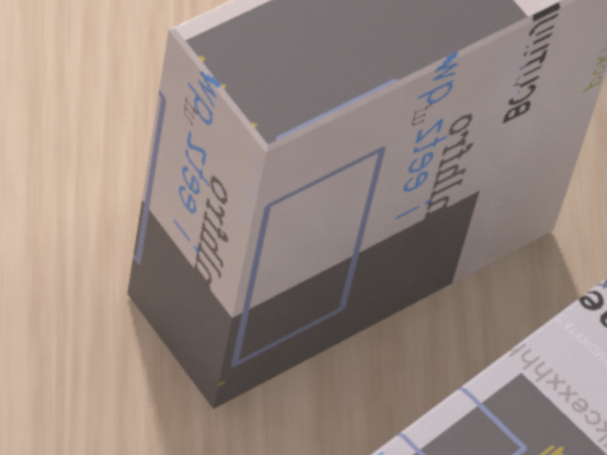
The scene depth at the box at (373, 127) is 23 inches.
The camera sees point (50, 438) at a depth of 25 inches.
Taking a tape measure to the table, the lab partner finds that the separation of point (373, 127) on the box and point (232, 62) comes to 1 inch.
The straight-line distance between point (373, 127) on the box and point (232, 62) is 1 inch.
